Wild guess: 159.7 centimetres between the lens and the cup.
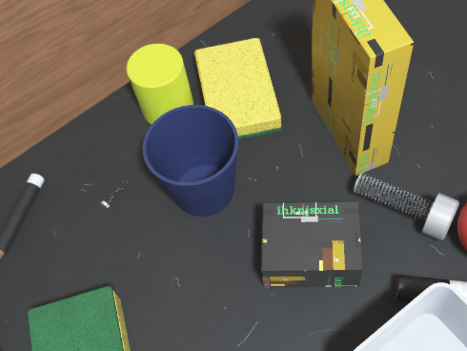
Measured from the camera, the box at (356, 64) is 48.4 centimetres away.
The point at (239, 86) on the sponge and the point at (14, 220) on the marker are 24.3 centimetres apart.
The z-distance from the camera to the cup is 59.6 centimetres.
